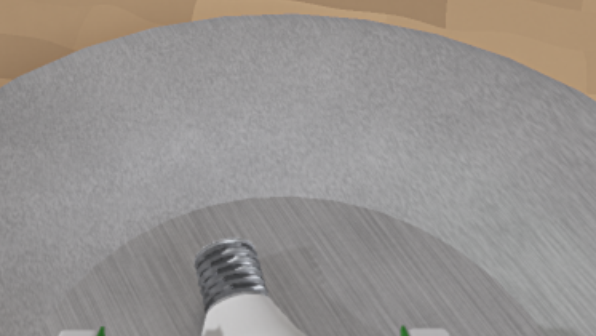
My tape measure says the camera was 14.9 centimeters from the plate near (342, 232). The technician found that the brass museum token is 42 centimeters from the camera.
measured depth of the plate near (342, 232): 14.9 centimeters
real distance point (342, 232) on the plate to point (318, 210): 0.7 centimeters
